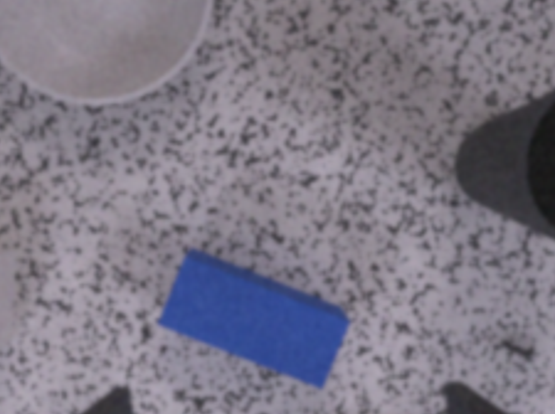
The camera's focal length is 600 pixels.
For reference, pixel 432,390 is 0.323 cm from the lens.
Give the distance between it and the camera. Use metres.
0.323 cm can't be right. It looks like about 0.323 m.

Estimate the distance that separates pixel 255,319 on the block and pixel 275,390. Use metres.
Roughly 0.057 m.

